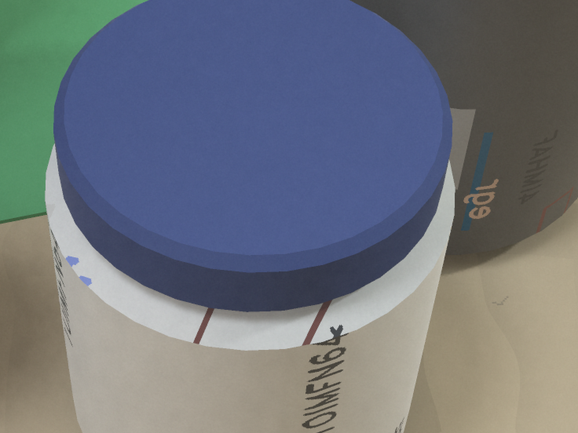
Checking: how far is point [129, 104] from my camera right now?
239 millimeters
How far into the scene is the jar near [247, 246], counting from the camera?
221 millimeters
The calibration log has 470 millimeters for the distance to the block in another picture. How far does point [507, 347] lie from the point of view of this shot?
325 millimeters
